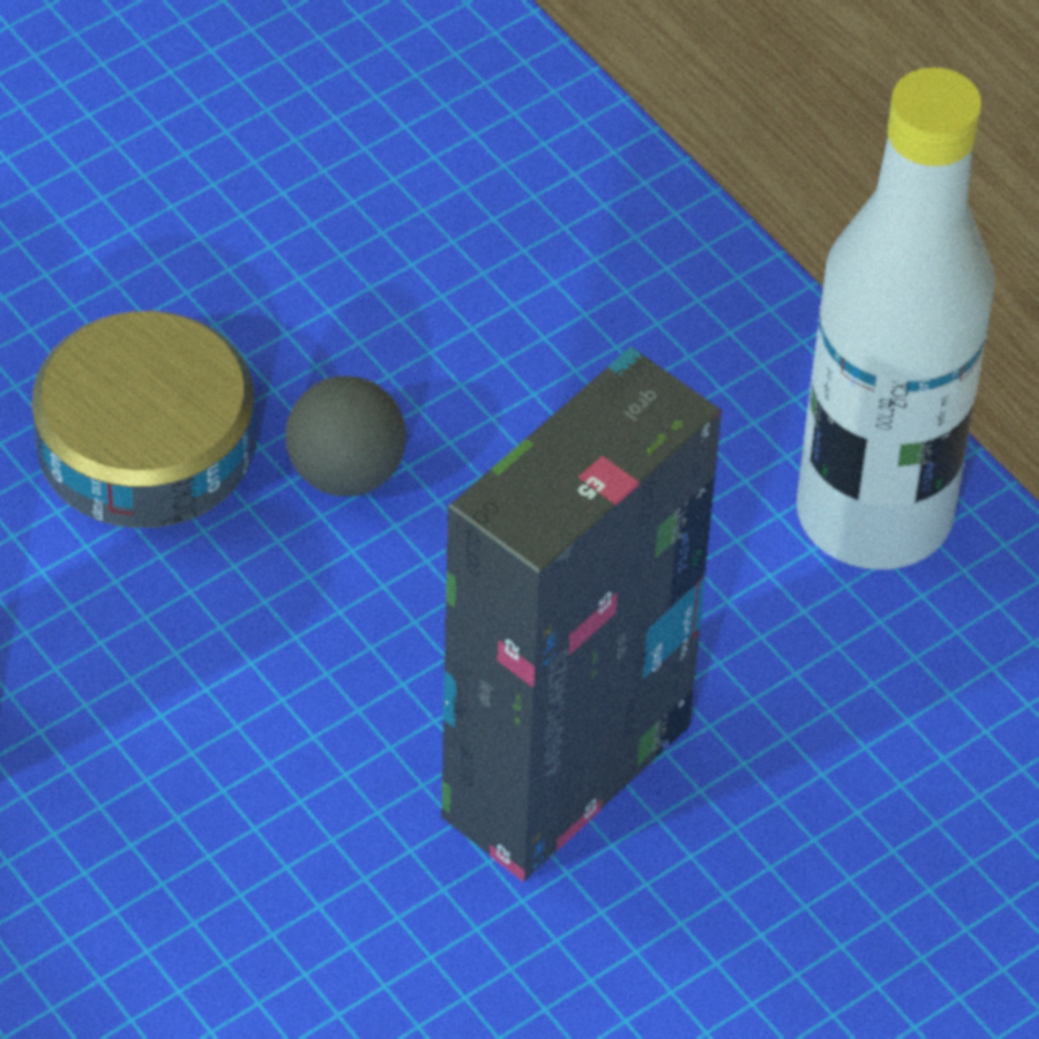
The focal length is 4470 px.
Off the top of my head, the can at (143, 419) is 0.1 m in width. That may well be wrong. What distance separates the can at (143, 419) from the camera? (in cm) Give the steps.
Actual span ~ 8.4 cm
Opposite edges: (33, 418), (254, 418)
Span in the image = 254 - 33 = 221 px
Distance = focal length * actual span / span in the image = 4470 * 8.4 / 221 = 169.9 cm
